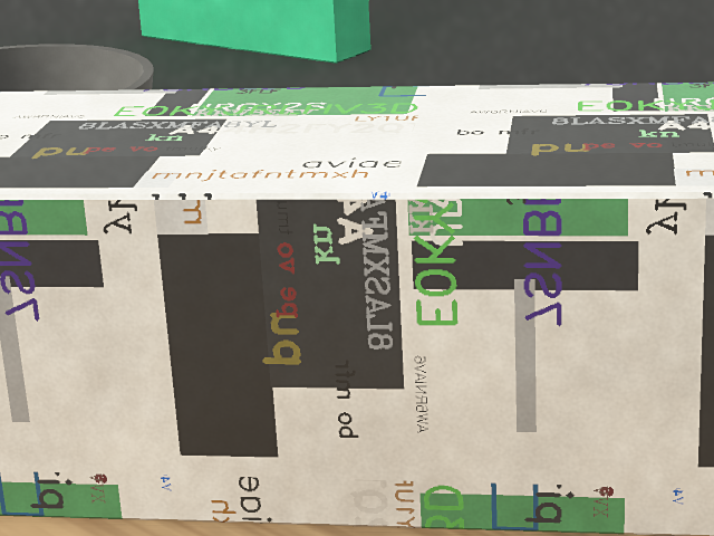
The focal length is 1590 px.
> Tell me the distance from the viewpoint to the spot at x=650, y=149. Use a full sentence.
The z-distance from the camera to the spot at x=650, y=149 is 27.4 cm.
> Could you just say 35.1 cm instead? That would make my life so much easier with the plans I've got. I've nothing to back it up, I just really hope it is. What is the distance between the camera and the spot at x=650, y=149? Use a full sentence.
The camera sees the spot at x=650, y=149 at a depth of 27.4 cm.
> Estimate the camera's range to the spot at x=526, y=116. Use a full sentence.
The spot at x=526, y=116 has a depth from the camera of 29.6 cm.
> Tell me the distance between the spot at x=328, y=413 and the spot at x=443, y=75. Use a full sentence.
The direct distance between the spot at x=328, y=413 and the spot at x=443, y=75 works out to 272.7 cm.
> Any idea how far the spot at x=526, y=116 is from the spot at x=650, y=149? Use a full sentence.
The Euclidean distance from the spot at x=526, y=116 to the spot at x=650, y=149 measures 3 cm.
